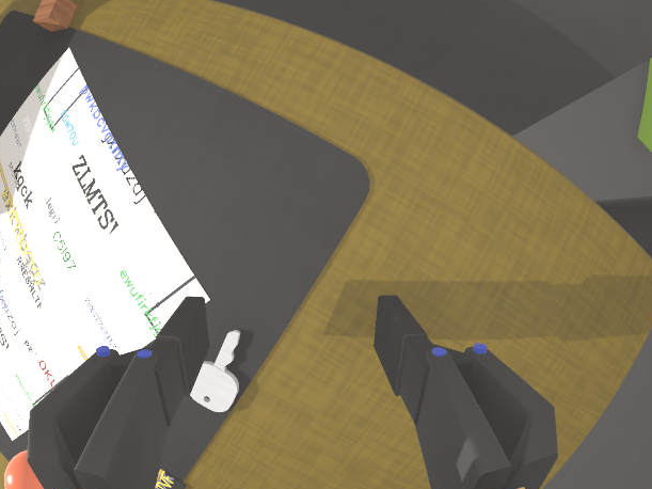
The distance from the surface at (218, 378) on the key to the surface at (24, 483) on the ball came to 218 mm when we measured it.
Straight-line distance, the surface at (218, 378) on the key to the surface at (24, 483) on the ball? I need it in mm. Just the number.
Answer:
218
